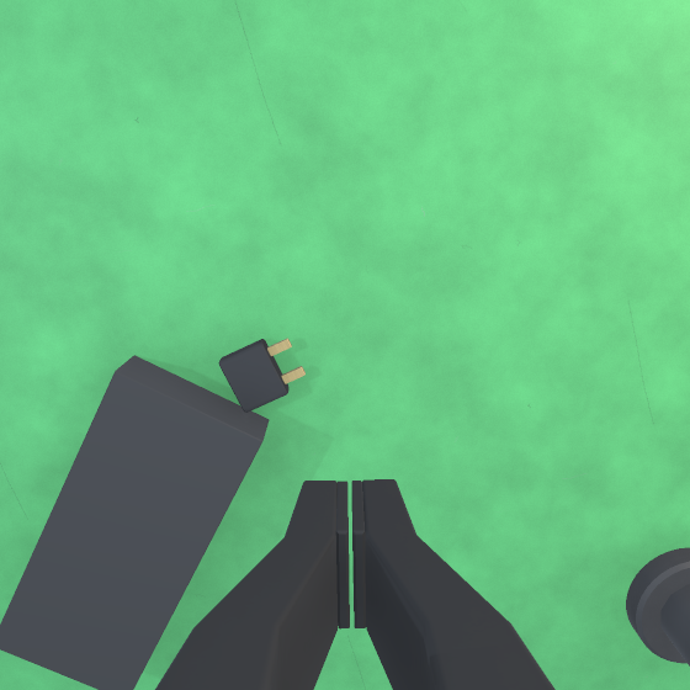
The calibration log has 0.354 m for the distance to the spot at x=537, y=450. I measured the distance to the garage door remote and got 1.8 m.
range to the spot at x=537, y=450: 0.354 m
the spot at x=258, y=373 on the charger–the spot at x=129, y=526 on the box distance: 0.101 m
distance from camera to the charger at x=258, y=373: 0.328 m
